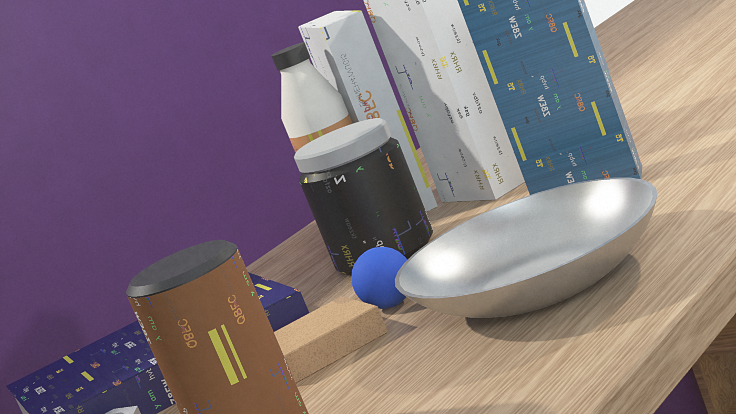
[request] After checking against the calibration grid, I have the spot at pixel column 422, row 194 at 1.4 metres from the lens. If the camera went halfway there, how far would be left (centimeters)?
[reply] 70
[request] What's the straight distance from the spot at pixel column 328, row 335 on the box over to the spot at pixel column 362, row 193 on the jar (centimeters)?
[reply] 20.8
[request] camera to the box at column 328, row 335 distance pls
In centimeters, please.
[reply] 106.8
